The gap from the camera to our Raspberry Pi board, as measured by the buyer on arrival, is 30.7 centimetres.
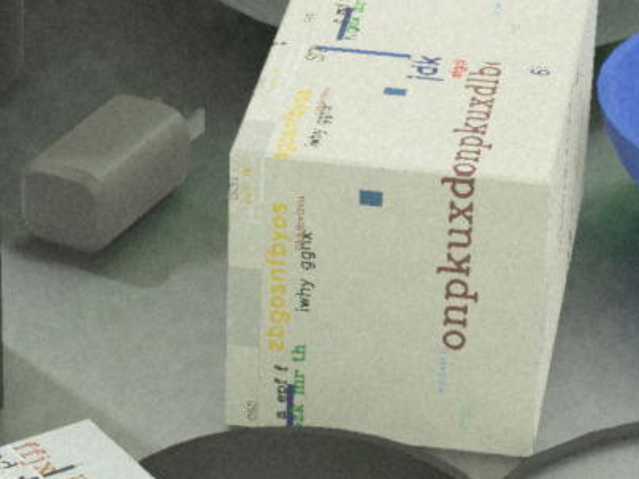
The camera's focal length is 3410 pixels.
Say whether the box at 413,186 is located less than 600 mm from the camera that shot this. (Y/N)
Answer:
N.
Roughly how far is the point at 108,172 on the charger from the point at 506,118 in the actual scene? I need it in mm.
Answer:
~120 mm.
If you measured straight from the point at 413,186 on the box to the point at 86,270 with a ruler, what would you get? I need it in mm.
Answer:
~125 mm.
